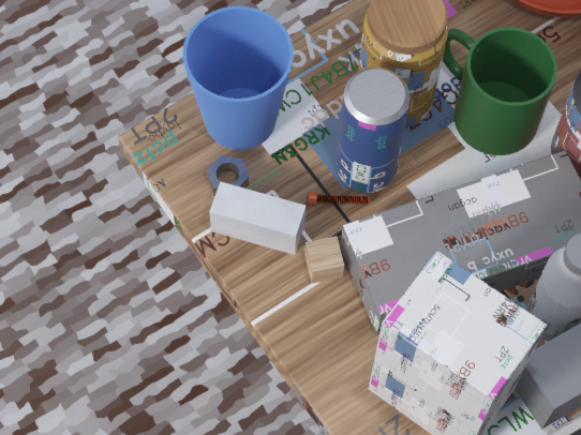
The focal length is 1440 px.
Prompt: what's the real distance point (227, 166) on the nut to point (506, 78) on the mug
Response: 0.265 metres

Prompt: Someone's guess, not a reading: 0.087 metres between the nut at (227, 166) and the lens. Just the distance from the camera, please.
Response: 1.257 metres

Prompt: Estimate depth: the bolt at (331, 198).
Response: 1.246 metres

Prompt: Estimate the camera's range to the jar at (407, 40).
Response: 1.158 metres

